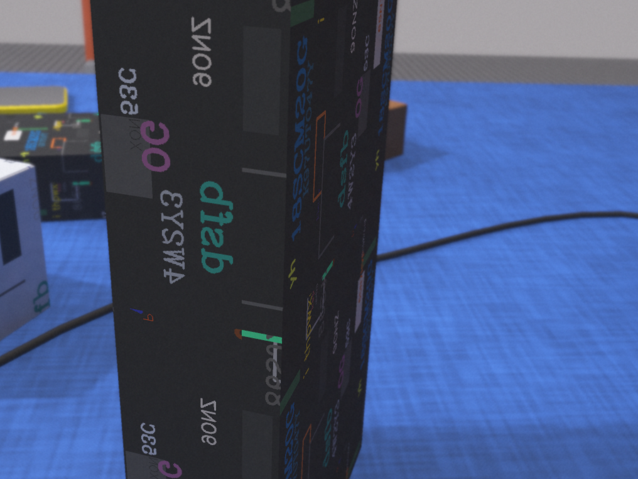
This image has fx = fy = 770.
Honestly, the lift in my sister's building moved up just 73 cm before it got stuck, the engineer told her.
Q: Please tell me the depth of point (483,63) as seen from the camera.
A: around 463.2 cm
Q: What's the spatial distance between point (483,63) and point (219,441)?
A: around 471.8 cm
